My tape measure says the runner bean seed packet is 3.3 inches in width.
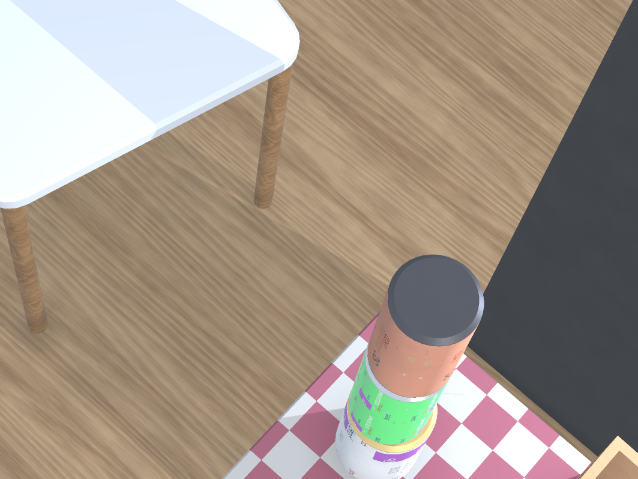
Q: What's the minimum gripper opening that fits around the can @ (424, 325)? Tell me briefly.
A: Around 2.5 inches across.
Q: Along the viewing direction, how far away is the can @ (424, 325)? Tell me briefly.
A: The depth is 41 inches.
